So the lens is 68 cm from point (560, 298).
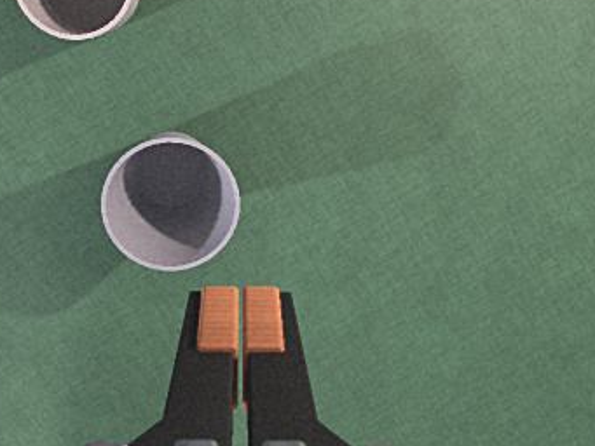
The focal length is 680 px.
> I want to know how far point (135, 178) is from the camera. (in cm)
56.6 cm.
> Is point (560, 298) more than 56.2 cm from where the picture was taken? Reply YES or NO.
YES.
